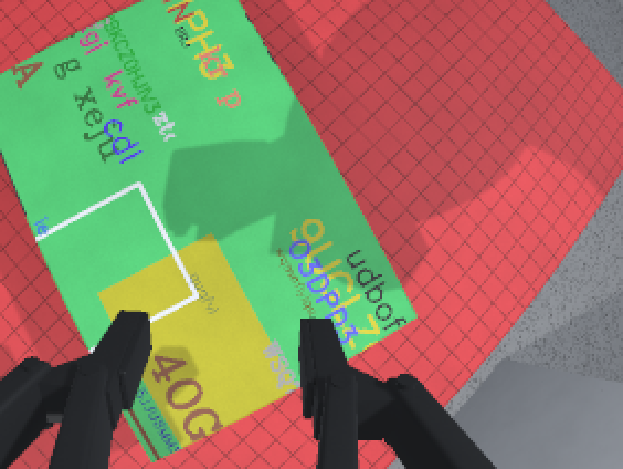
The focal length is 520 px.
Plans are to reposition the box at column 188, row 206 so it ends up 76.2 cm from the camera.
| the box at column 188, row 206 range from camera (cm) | 19.7 |
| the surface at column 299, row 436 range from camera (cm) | 23.7 |
